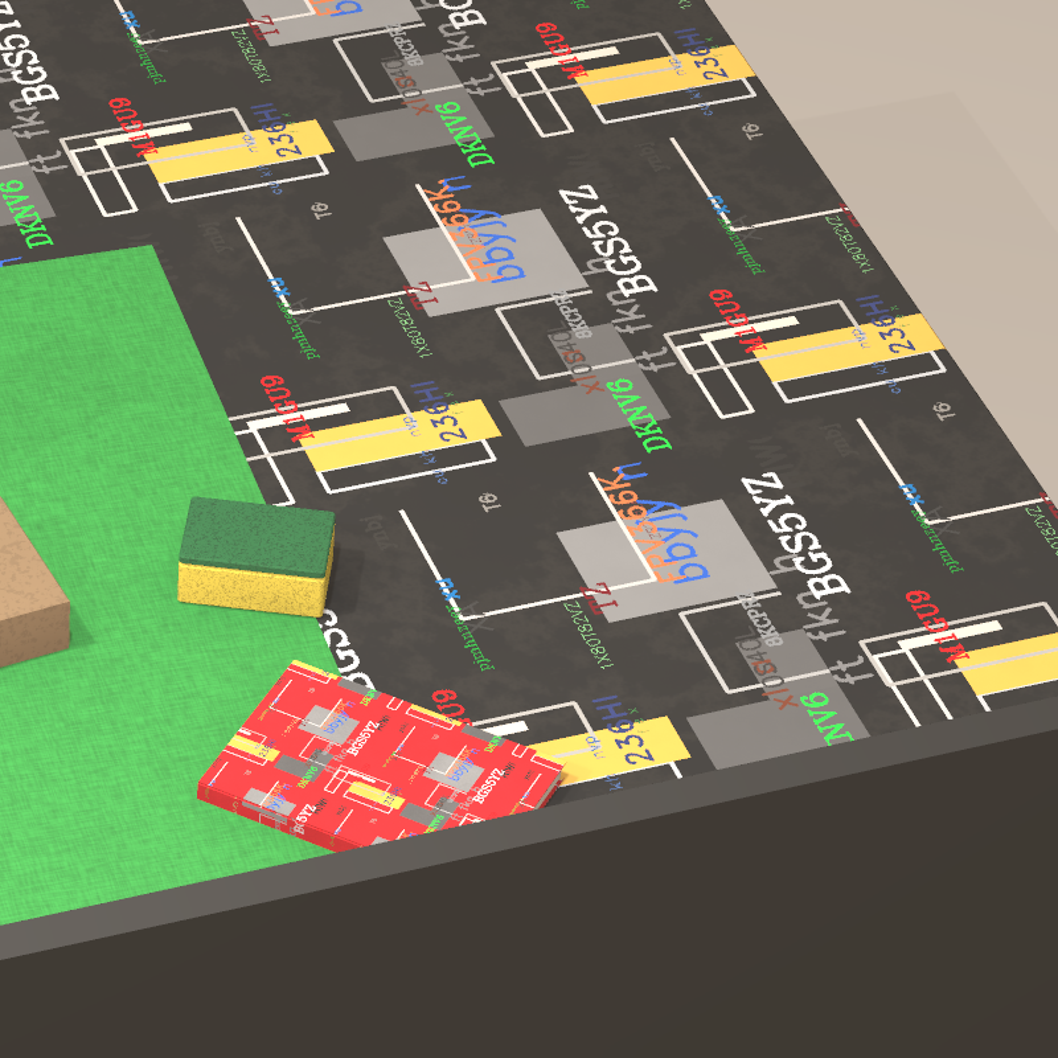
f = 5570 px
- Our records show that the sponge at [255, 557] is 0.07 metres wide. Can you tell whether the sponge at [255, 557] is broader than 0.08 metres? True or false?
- false
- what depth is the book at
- 2.5 metres
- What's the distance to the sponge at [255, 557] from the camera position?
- 2.58 metres
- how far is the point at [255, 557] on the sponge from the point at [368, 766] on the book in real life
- 0.13 metres
